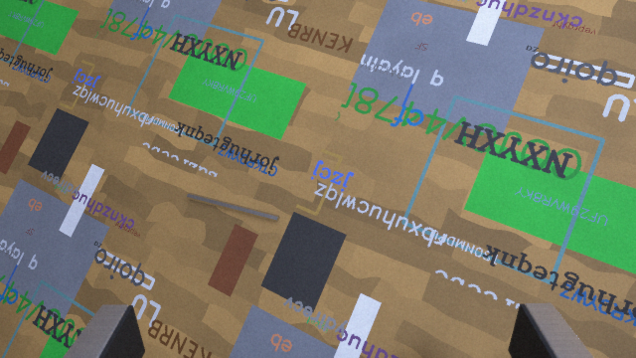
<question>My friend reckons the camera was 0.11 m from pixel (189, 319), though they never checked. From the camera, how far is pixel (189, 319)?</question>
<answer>0.19 m</answer>
